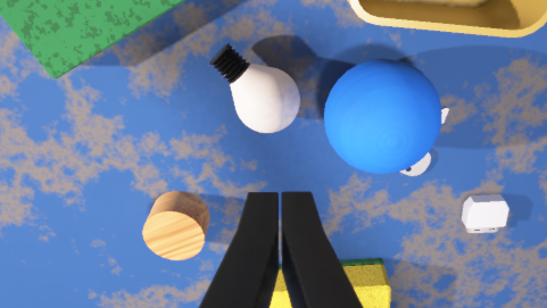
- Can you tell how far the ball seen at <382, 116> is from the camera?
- It's 22 centimeters away.
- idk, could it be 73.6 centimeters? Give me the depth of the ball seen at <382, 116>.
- The camera is 22 centimeters from the ball seen at <382, 116>.
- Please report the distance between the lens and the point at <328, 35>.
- That's 26.4 centimeters.
